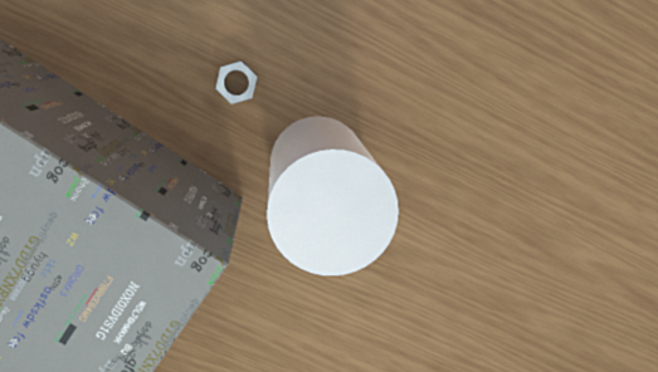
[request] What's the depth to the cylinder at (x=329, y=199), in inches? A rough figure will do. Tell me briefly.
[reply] About 8 inches from the camera.
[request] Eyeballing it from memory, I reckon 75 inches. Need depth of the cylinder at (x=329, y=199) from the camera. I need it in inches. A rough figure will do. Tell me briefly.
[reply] Depth: 8 inches.
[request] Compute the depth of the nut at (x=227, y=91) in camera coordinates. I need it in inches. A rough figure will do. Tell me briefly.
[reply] It's 11 inches away.
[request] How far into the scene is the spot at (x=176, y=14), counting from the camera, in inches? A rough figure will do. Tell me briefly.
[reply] 11 inches.
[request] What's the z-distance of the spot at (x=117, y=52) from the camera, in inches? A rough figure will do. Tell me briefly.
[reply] The depth is 11 inches.
